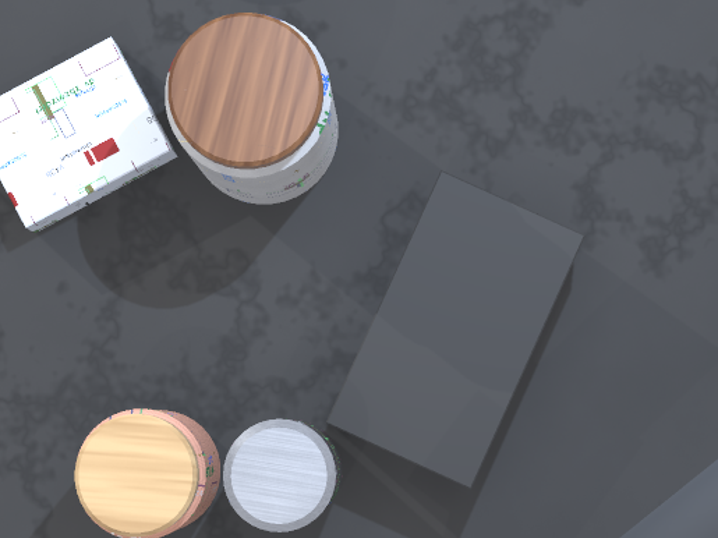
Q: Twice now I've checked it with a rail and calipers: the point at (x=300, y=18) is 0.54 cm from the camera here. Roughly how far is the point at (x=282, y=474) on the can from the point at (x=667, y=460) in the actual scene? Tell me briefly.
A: I'd say 23.7 cm.
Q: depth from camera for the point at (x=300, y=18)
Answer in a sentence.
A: About 120 cm, going by the photo. Is 0.54 cm a typo?
